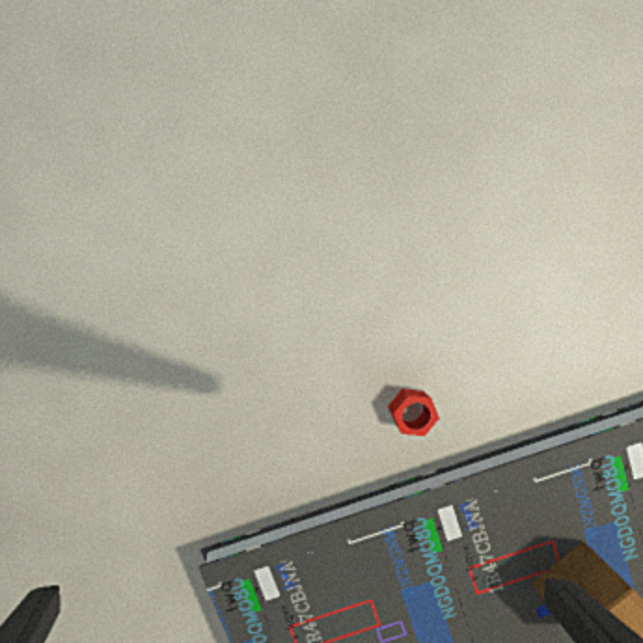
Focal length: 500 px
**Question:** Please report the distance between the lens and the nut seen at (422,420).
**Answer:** around 17 centimetres

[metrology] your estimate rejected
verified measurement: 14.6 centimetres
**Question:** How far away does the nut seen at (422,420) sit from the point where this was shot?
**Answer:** 14.6 centimetres

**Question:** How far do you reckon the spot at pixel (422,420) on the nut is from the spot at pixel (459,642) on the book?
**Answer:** around 6.7 centimetres

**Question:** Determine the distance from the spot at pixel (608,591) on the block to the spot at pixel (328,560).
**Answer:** around 6.9 centimetres

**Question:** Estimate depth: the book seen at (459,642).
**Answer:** around 15.6 centimetres

